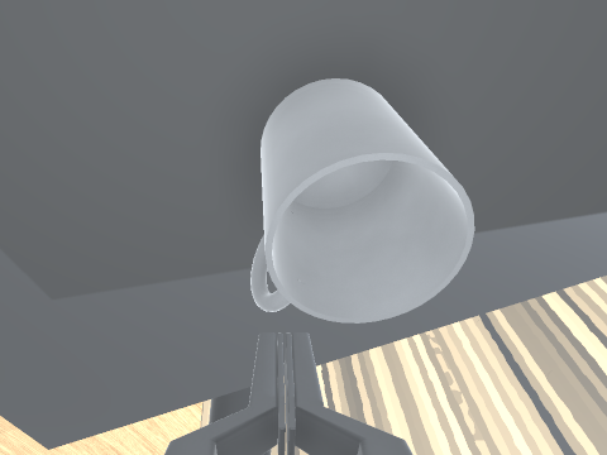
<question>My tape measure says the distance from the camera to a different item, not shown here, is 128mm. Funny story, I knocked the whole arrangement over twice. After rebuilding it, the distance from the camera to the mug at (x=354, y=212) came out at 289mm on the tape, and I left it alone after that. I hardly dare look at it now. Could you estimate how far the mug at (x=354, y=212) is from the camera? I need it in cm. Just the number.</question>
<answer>28.9</answer>
